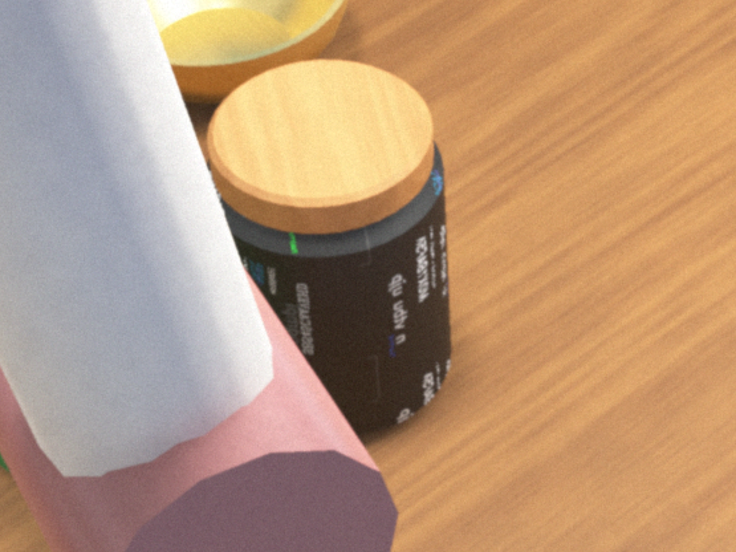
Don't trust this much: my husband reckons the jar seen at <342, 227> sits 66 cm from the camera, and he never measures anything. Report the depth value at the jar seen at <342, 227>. 77.3 cm
